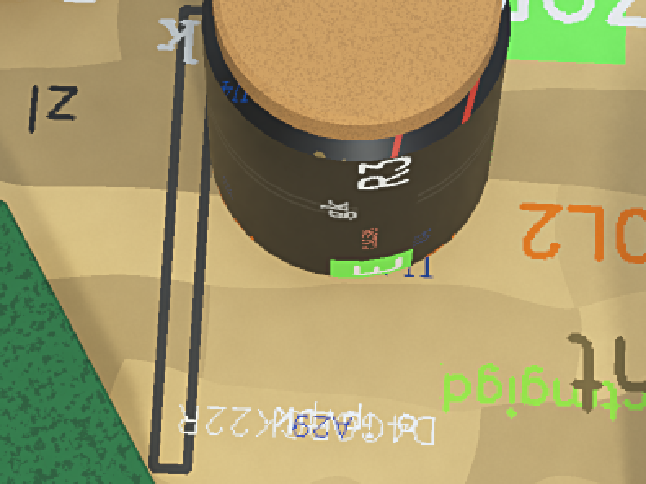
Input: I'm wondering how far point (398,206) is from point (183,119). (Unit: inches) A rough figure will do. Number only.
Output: 4
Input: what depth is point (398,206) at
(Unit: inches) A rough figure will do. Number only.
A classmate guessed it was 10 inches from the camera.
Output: 36
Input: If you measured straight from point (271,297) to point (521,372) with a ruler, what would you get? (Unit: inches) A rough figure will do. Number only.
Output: 3
